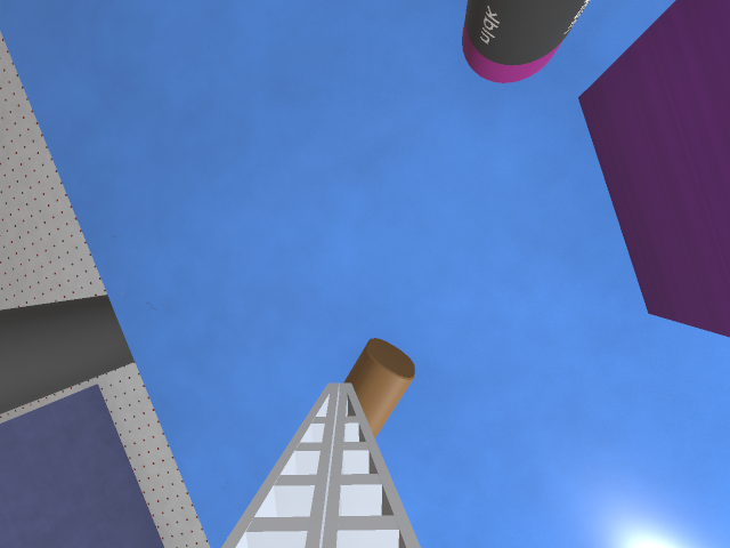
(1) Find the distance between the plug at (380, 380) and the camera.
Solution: approximately 0.139 metres
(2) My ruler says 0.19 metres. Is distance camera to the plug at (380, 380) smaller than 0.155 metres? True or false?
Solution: false
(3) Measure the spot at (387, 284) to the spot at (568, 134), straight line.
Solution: approximately 0.157 metres
